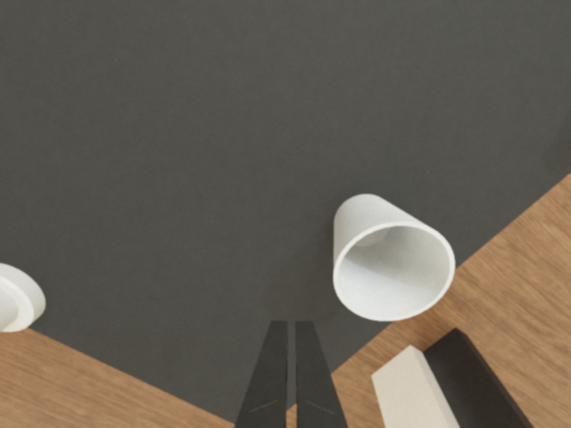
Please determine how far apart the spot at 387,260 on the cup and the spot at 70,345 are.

~426mm

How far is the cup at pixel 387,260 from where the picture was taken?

The cup at pixel 387,260 sits about 270mm away.

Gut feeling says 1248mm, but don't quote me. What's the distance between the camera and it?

Somewhere near 270mm.

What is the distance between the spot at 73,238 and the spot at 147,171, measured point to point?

Estimated: 126mm.

